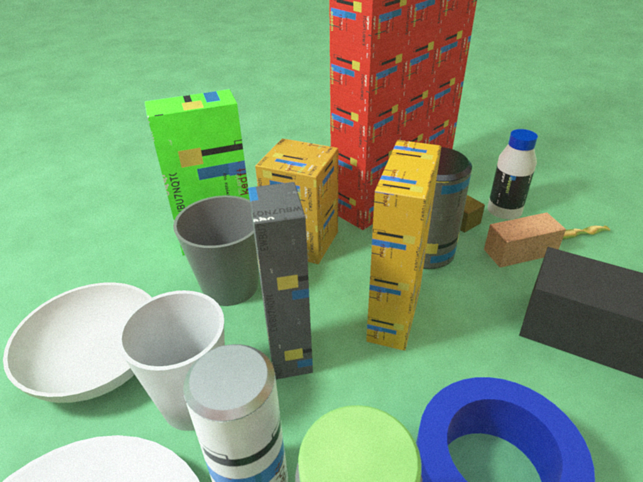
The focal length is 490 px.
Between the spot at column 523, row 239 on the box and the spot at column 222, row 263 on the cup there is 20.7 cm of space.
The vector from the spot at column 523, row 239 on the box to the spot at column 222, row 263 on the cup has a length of 20.7 cm.
